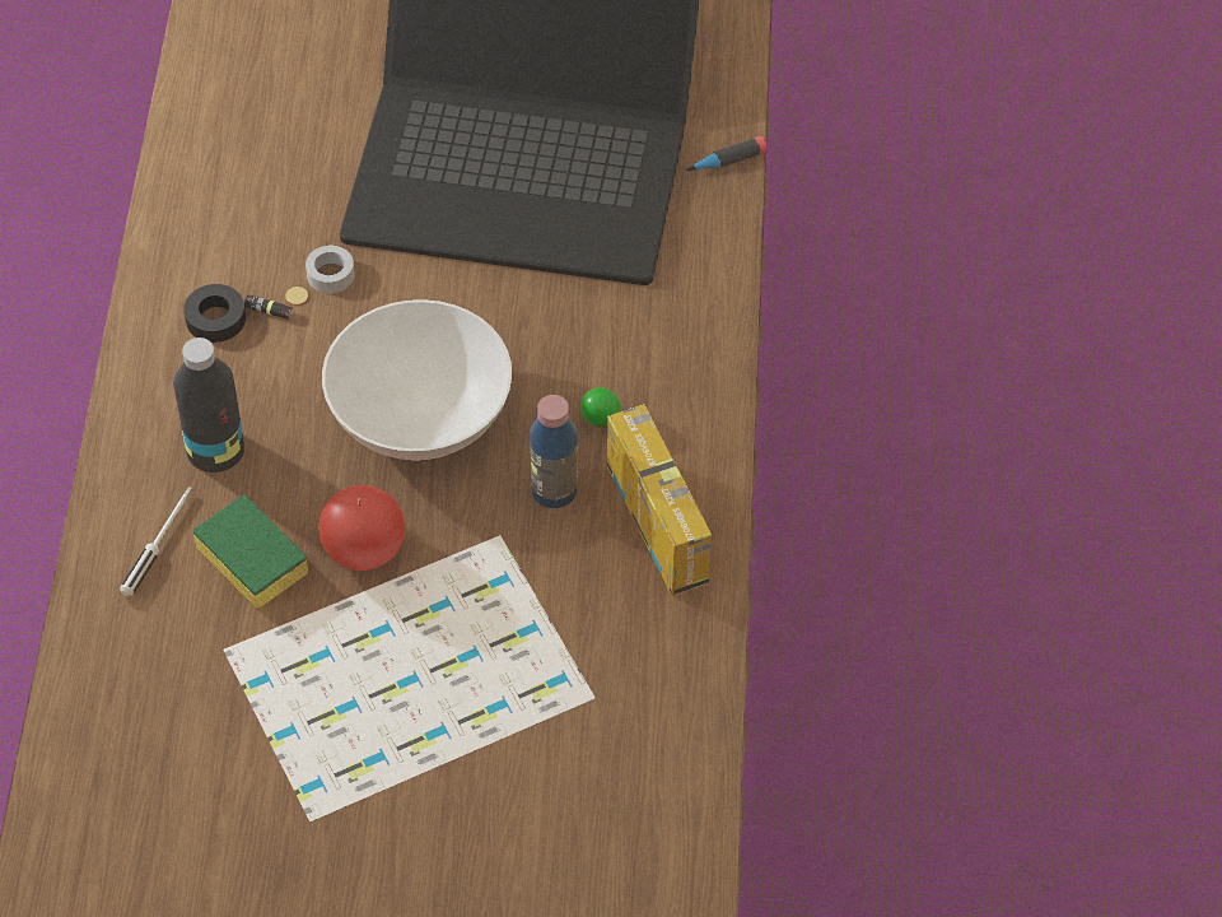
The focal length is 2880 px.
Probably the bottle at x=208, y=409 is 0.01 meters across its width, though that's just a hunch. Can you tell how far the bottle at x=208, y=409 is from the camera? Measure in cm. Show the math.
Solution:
Real size ≈ 5.6 cm
Opposite edges: (179, 410), (235, 399)
Apparent size = sqrt((235 - 179)^2 + (410 - 399)^2) = 57 px
Distance from the camera = focal length * real size / apparent size = 2880 * 5.6 / 57 = 282.9 cm
